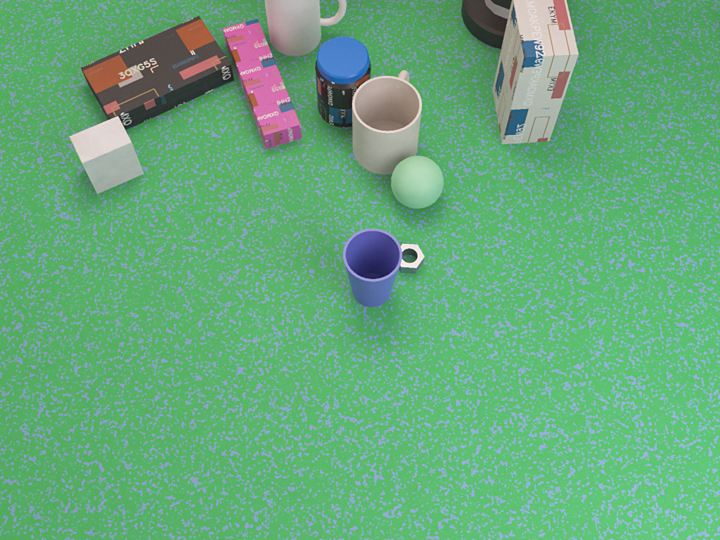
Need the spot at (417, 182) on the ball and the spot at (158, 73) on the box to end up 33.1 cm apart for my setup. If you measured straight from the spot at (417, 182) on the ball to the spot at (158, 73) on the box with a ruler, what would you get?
38.9 cm
